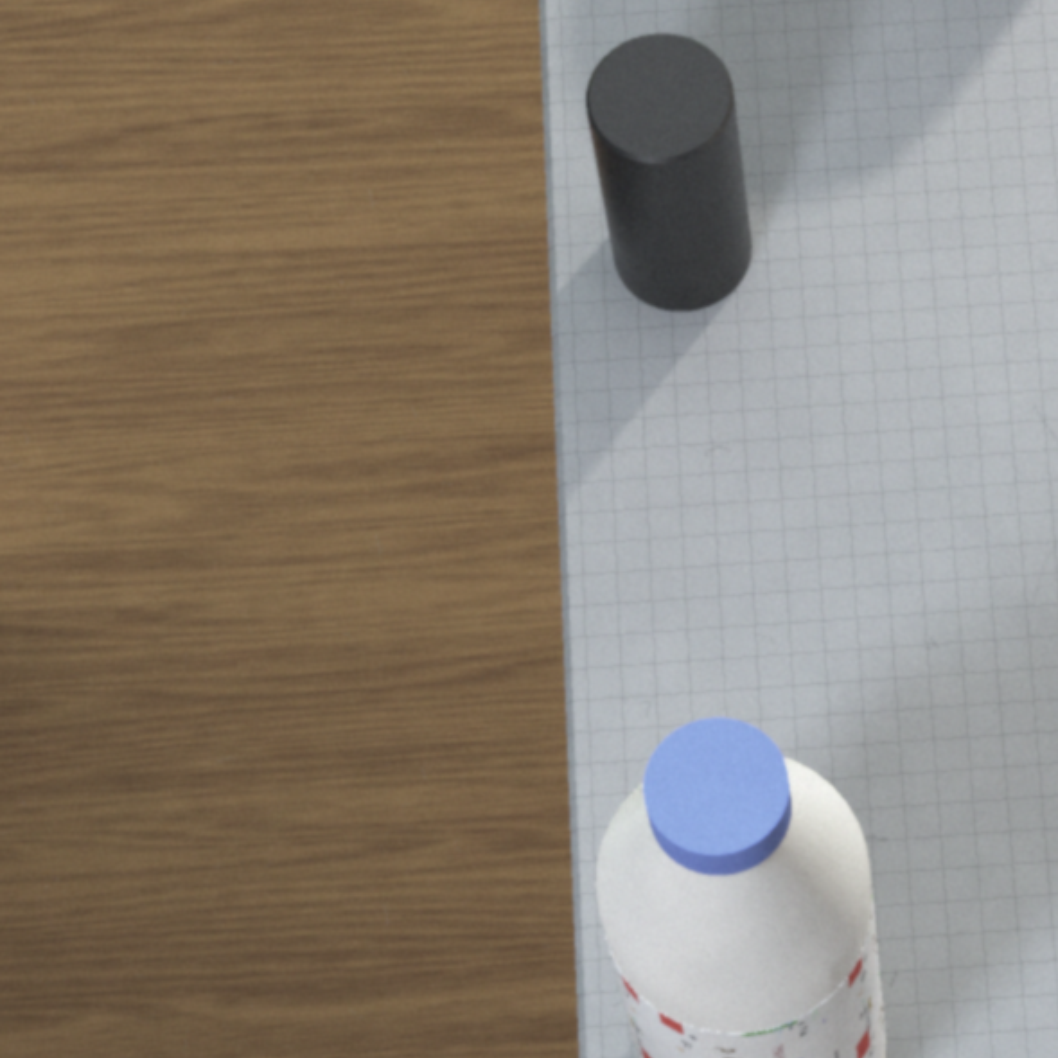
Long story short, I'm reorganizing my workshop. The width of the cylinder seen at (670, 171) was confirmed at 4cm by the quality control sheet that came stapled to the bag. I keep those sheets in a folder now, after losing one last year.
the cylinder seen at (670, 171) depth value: 122cm
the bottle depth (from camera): 105cm
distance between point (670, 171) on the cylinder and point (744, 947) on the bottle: 27cm
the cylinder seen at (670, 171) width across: 4cm
